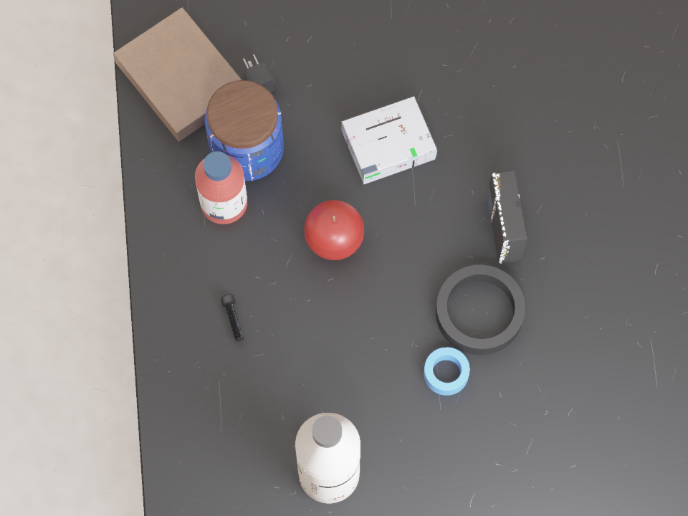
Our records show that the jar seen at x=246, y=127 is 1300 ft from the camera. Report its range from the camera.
That 1300 ft doesn't fit this picture. I'd estimate 6.5 ft.
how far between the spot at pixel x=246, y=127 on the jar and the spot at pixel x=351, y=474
Around 1.3 ft
